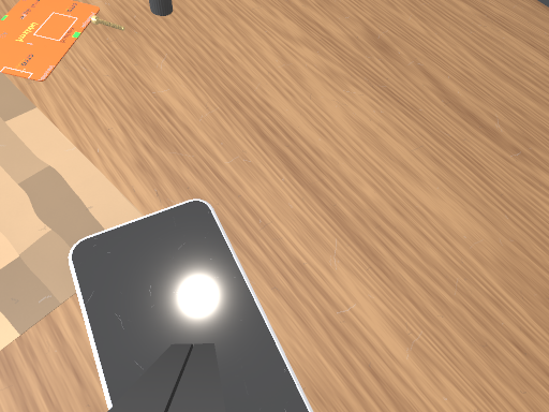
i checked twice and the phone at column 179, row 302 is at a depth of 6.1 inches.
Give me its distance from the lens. 6.1 inches.
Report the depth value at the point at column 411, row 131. 9.5 inches.
